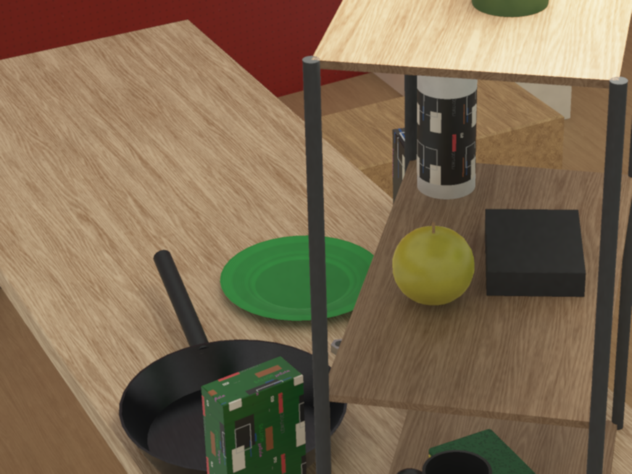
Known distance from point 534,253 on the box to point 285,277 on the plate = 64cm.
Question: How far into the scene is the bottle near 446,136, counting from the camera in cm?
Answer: 170

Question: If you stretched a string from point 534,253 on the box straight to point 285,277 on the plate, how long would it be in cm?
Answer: 64

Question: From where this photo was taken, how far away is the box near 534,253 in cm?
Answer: 159

